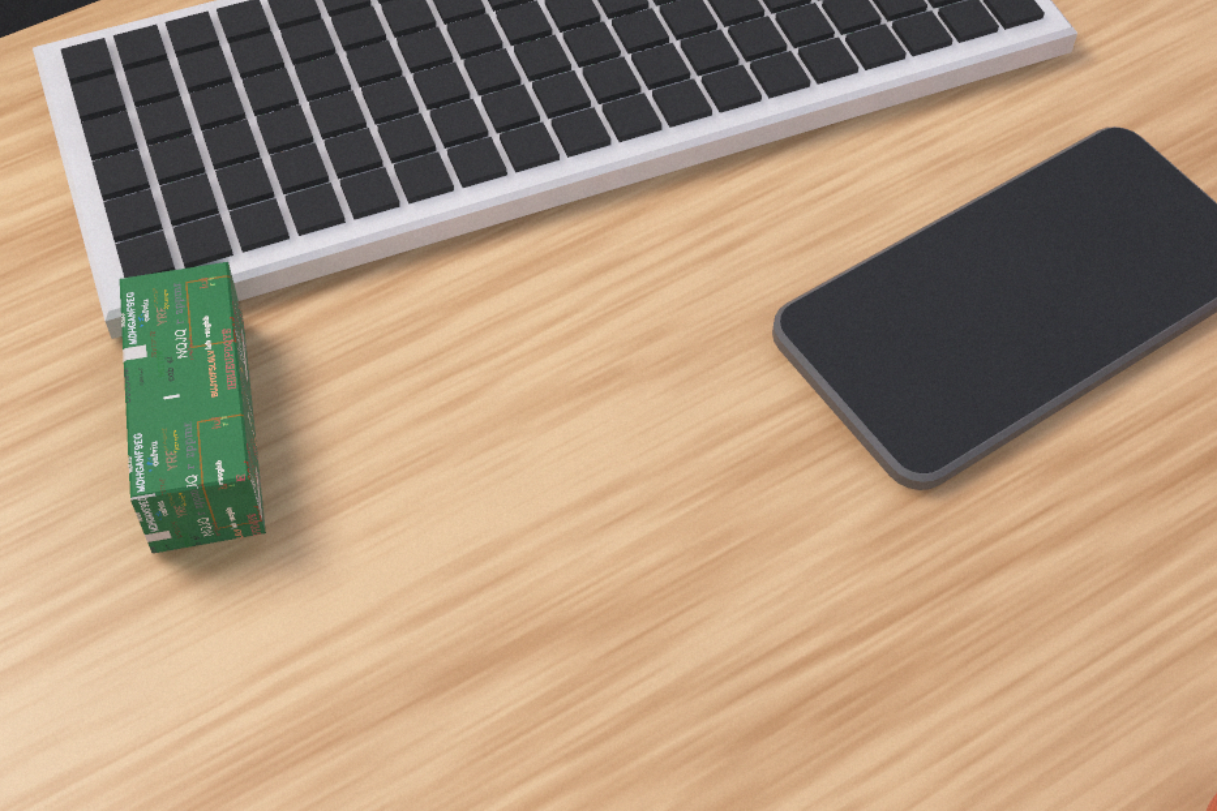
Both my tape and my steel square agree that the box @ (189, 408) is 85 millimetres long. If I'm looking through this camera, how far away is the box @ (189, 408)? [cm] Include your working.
True size = 8.5 cm, as given
Opposite edges: (172, 270), (201, 544)
Apparent size = sqrt((201 - 172)^2 + (544 - 270)^2) = 276 px
Focal length ≈ 1710 px
Distance = focal length * true size / apparent size = 1710 * 8.5 / 276 = 52.7 cm
